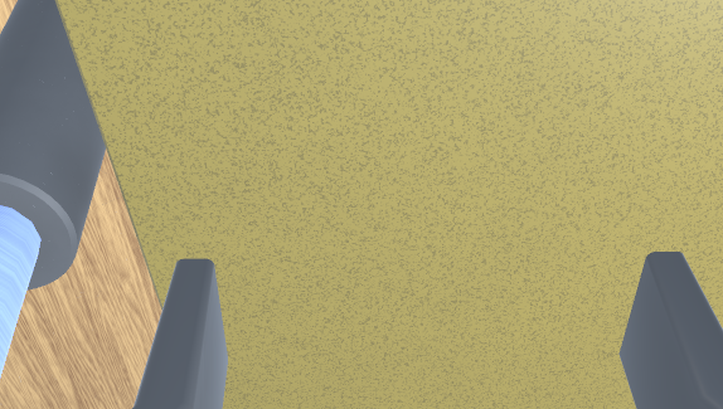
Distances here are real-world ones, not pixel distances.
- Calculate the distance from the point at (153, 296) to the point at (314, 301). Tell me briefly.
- roughly 132.4cm
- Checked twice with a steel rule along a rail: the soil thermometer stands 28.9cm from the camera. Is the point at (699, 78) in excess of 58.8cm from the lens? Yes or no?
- No.
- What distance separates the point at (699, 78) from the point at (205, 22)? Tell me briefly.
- 26.2cm or so.
